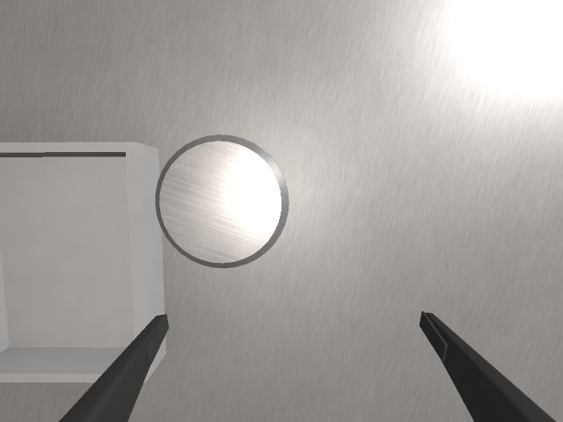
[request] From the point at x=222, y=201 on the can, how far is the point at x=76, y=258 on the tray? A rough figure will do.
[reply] about 20 centimeters
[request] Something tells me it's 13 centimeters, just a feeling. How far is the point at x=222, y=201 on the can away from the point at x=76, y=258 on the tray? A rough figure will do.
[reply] about 20 centimeters
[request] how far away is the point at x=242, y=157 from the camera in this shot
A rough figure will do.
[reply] about 16 centimeters
